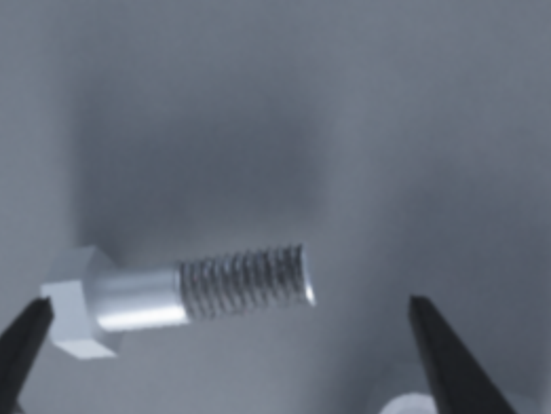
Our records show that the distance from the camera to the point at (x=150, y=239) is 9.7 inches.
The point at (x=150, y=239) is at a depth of 9.7 inches.
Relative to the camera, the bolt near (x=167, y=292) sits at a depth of 8.5 inches.
